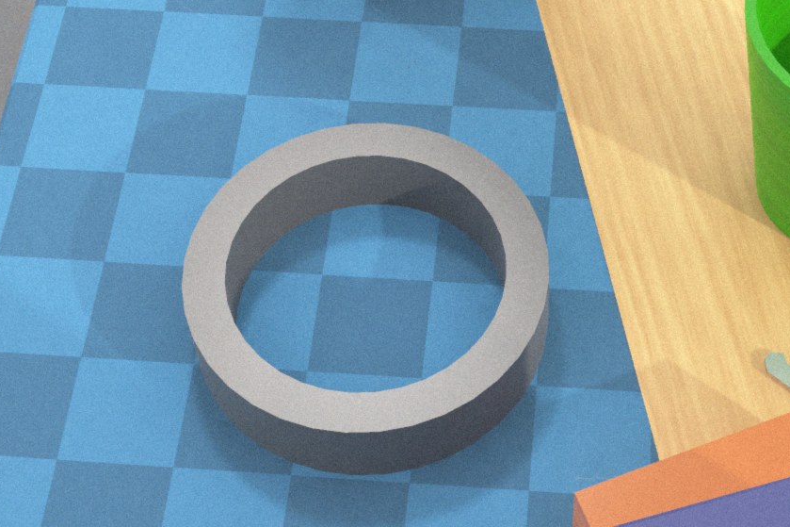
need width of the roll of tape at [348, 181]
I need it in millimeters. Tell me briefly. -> 98 millimeters wide.
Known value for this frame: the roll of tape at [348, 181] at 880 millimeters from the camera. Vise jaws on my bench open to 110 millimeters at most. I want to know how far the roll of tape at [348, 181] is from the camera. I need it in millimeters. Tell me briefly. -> That's 880 millimeters.
